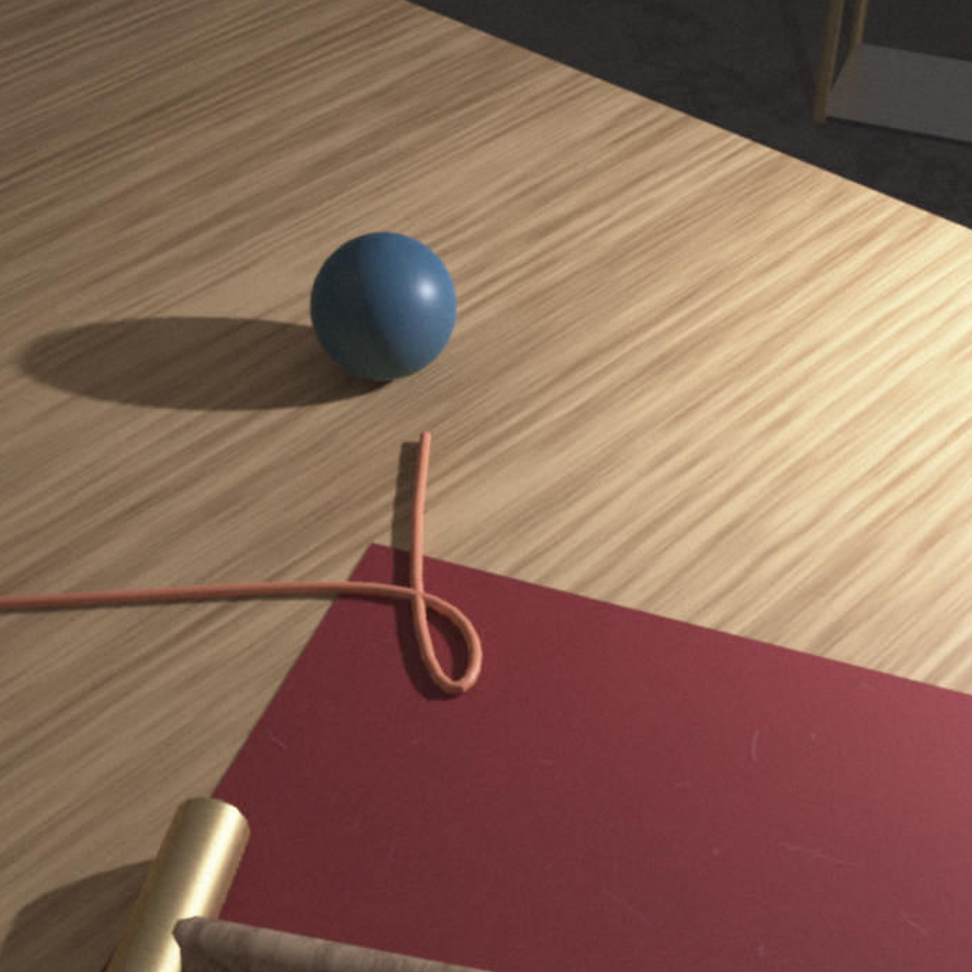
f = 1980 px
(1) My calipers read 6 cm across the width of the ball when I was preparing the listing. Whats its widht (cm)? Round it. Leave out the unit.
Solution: 6
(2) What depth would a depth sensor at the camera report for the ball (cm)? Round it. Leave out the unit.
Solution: 81
